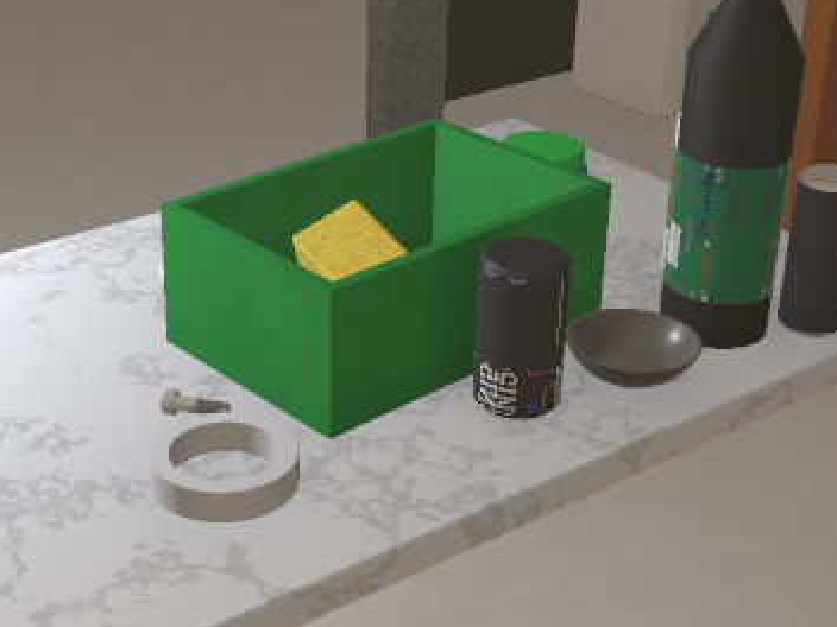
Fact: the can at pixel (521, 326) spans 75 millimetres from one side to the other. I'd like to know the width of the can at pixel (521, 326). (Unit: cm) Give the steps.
Actual size = 7.5 cm (from the question)
So the width is 7.5 cm.
